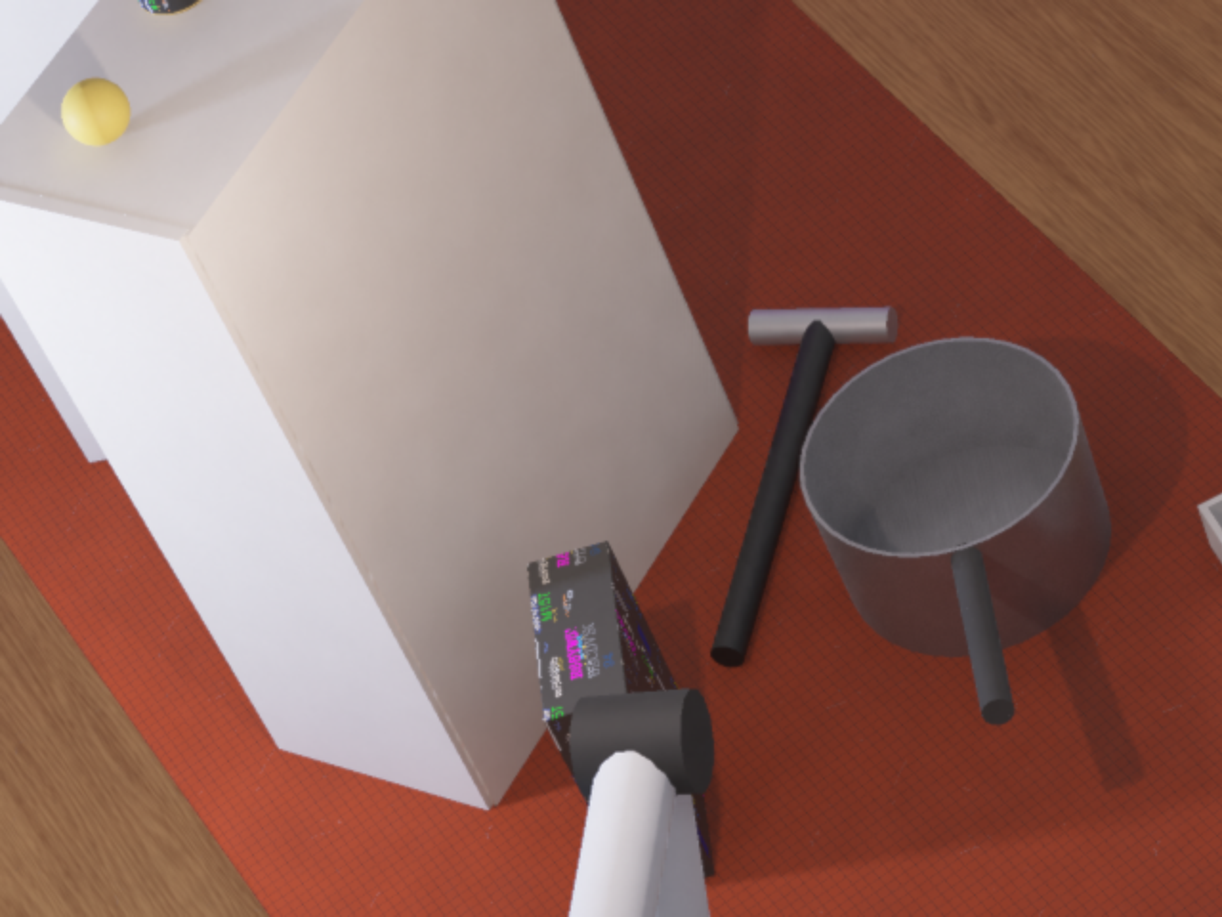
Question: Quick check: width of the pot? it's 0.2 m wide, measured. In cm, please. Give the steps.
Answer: Physical size ≈ 20.0 cm (from the question)
Answer: 20.0 cm
